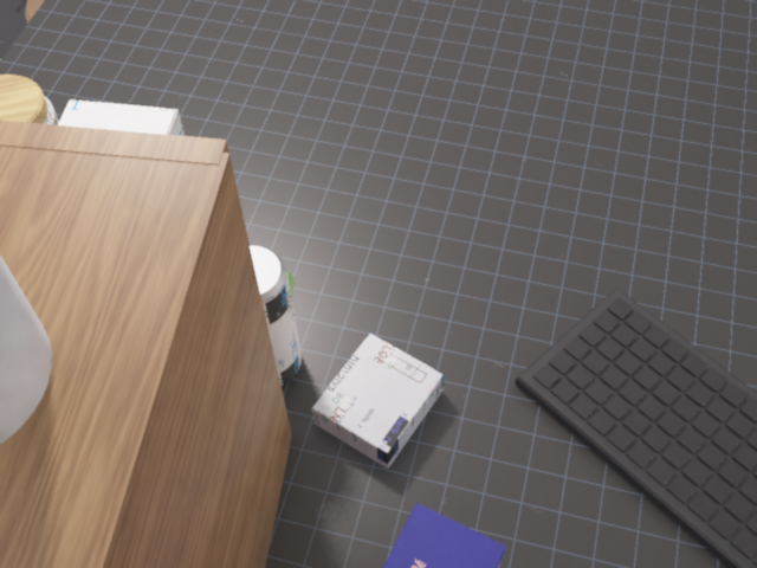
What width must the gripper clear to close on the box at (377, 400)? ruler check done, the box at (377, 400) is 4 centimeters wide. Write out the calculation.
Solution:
Actual size = 4.0 cm (from the question)
Answer: 4.0 cm
